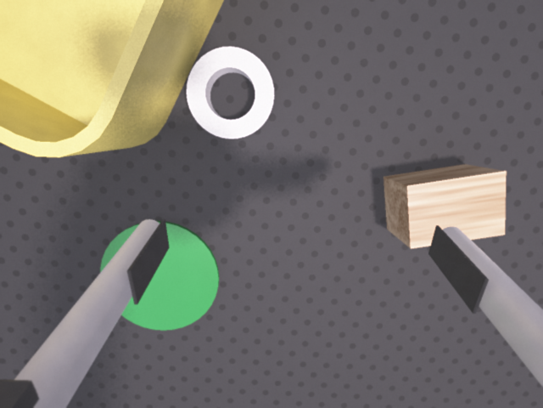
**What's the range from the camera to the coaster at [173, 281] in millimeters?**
247 mm.

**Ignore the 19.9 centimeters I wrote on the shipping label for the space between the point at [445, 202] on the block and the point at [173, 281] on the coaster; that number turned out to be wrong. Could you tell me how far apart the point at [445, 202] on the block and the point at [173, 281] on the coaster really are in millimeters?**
201 mm.

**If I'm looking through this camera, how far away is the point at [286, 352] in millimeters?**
268 mm.

